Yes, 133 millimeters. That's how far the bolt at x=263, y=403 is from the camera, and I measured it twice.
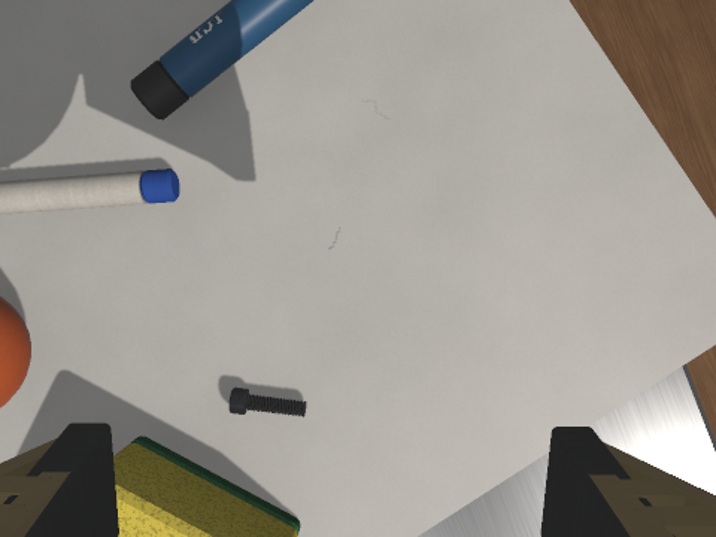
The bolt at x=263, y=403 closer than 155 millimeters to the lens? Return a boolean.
True
